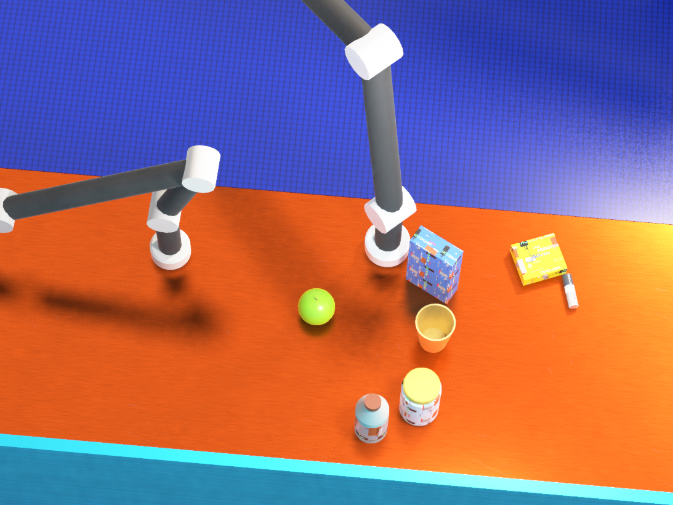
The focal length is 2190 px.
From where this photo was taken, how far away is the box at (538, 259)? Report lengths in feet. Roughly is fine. 14 feet
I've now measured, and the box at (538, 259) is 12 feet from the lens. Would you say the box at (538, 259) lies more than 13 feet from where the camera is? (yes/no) No
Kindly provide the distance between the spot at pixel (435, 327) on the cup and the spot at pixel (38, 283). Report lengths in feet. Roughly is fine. 2 feet
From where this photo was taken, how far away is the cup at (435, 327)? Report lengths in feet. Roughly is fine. 12 feet
